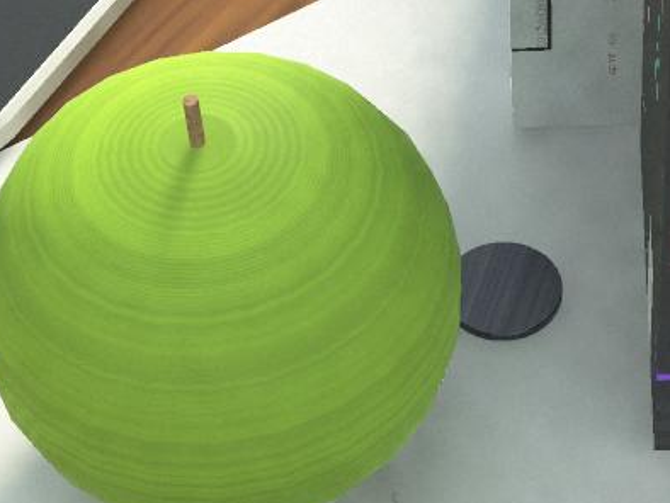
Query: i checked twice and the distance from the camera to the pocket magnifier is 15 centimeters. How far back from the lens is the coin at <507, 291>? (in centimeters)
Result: 49.2 centimeters
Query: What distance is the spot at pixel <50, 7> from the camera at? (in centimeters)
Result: 53.8 centimeters
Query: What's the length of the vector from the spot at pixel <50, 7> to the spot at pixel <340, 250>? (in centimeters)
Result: 14.3 centimeters
